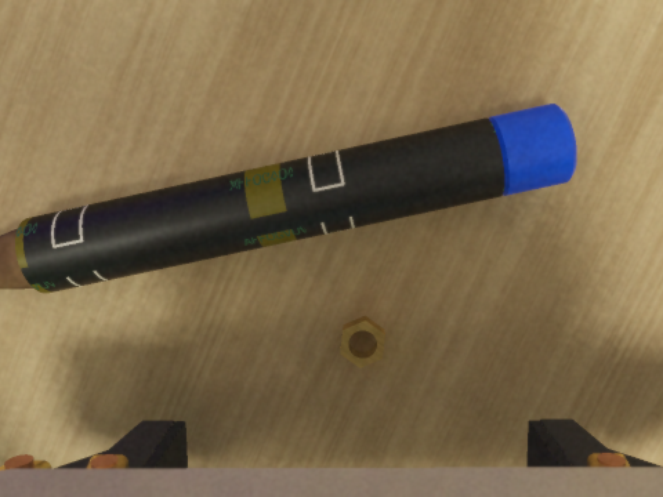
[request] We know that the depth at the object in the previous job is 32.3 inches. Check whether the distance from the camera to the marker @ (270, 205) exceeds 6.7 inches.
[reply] No.
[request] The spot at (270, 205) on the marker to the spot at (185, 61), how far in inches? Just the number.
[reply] 1.6
